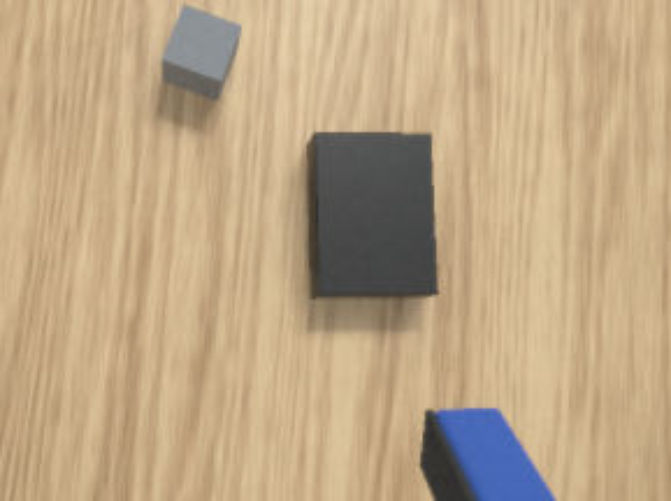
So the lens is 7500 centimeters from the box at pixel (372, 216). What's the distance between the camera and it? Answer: About 39.8 centimeters, going by the photo. Is 7500 centimeters a typo?
